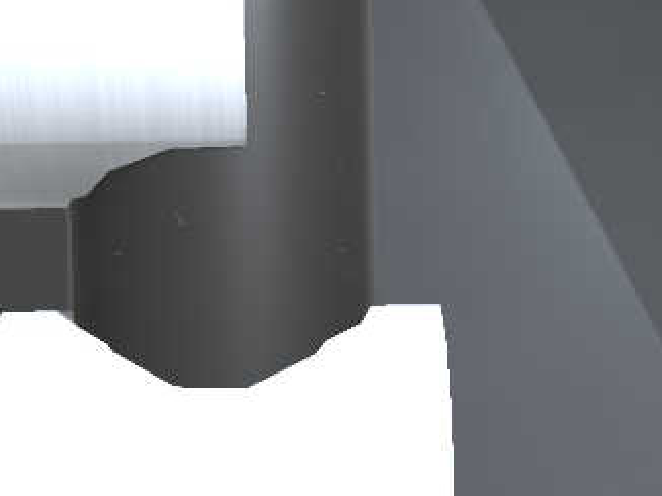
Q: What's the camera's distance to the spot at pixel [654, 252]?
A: 25.7 inches
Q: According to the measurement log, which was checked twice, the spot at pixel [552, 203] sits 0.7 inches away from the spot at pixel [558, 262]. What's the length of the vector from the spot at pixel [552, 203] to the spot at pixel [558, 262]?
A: 0.7 inches
